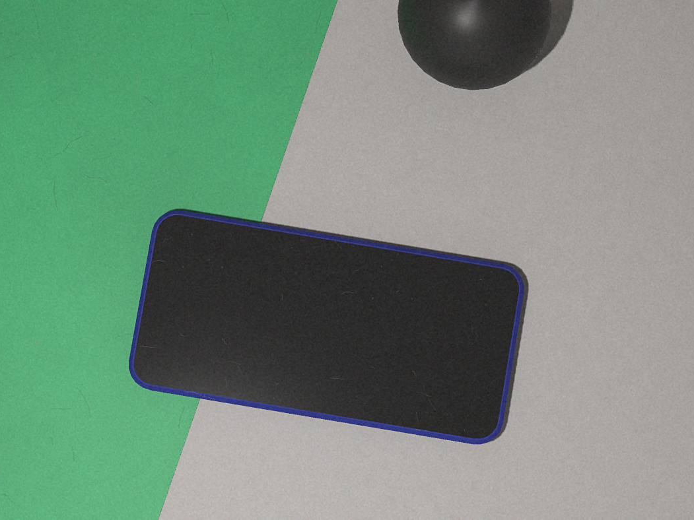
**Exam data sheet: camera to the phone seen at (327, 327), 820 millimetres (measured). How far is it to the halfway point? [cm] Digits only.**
41

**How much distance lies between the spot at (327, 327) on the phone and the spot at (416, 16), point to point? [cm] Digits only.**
12.1

